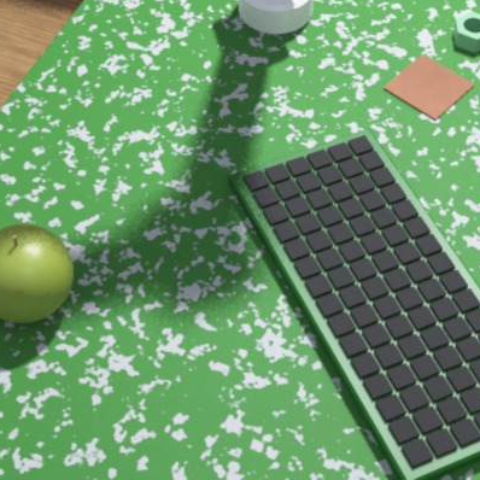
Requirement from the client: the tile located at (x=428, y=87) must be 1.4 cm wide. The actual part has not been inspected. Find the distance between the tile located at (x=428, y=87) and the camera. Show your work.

Actual span: about 5.7 cm
Edges: (402, 70), (455, 103)
Apparent span = sqrt((455 - 402)^2 + (103 - 70)^2) = 62 px
Focal length: about 1200 px
Depth = focal length * actual span / apparent span = 1200 * 5.7 / 62 = 110.3 cm
